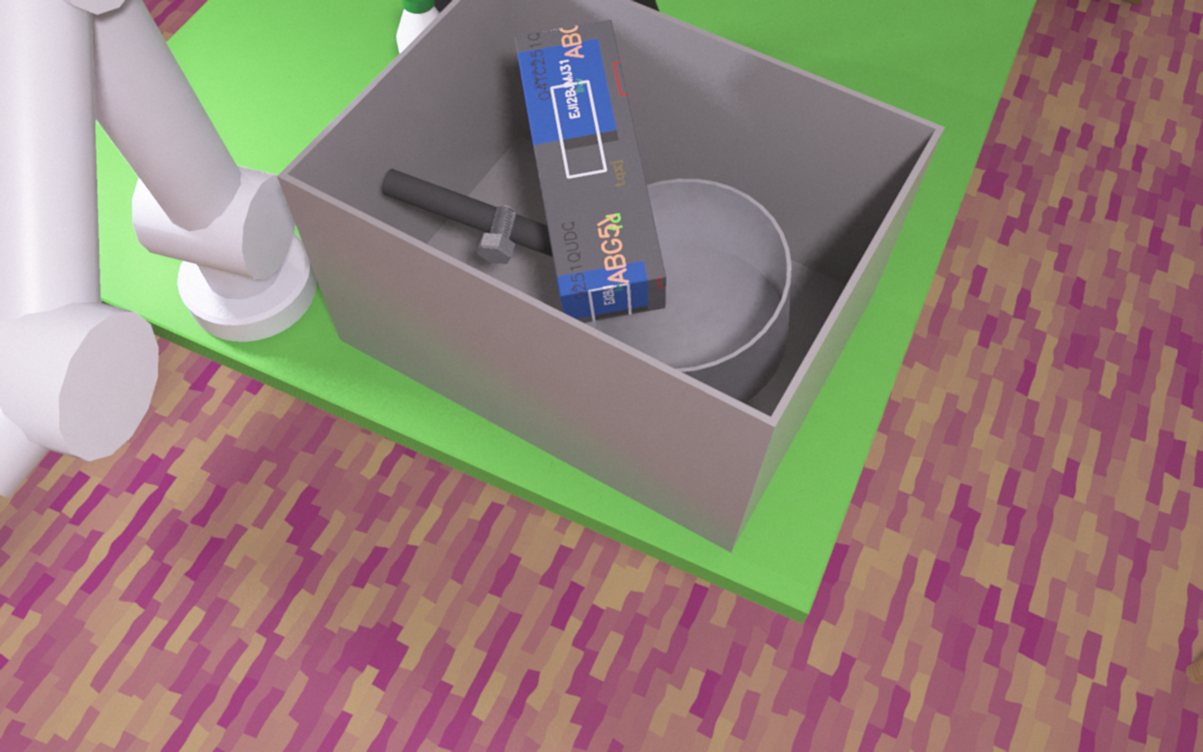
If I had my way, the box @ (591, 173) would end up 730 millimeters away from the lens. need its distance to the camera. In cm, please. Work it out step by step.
Physical size ≈ 7.4 cm
Edges: (540, 181), (641, 163)
Size in pixels = √((641 − 540)² + (181 − 163)²) = 103 px
Focal length ≈ 1010 px
Distance = focal length × physical size ÷ size in pixels = 1010 × 7.4 ÷ 103 = 72.6 cm
